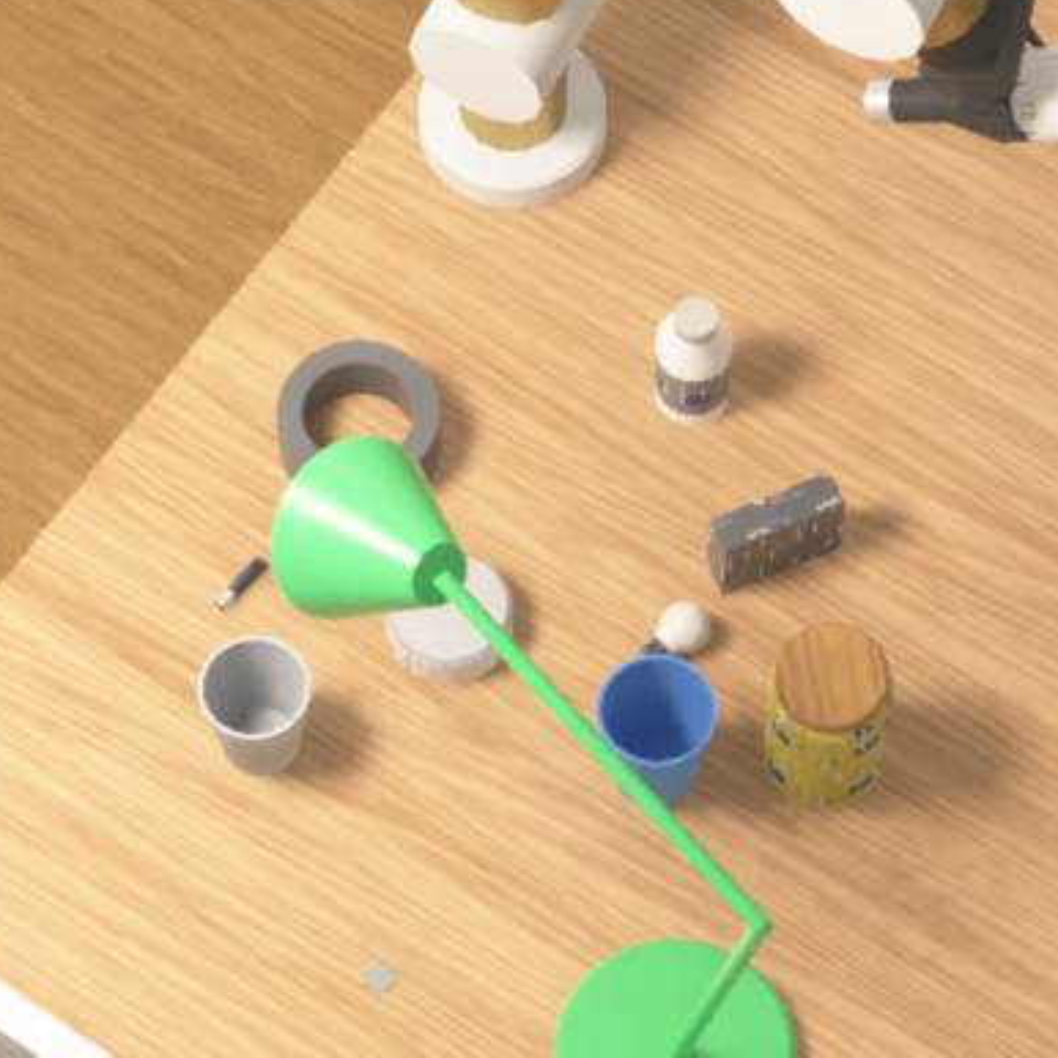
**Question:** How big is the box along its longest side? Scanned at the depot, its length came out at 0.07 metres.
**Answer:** 0.07 metres.

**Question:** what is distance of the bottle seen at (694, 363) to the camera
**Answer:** Roughly 2.43 metres.

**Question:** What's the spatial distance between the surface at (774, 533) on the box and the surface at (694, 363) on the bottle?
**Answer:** Roughly 0.09 metres.

